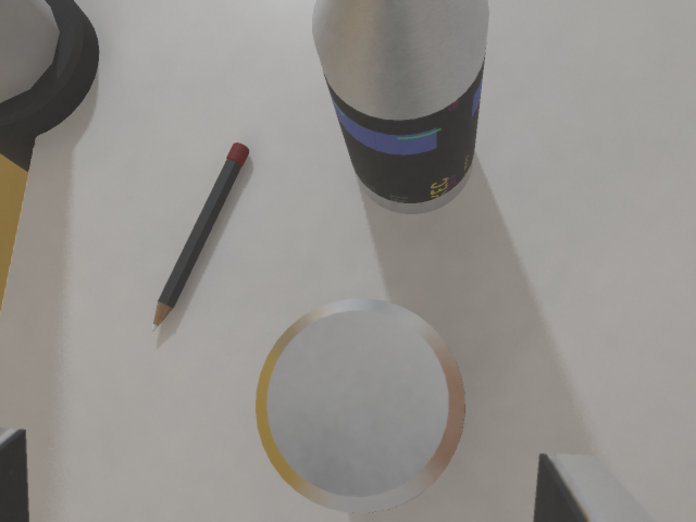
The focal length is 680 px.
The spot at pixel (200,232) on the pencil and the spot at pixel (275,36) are 0.113 meters apart.
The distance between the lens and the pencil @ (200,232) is 0.322 meters.
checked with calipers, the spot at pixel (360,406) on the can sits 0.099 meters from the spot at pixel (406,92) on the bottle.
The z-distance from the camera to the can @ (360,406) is 0.166 meters.
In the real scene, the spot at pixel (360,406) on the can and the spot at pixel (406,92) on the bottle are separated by 0.099 meters, point to point.
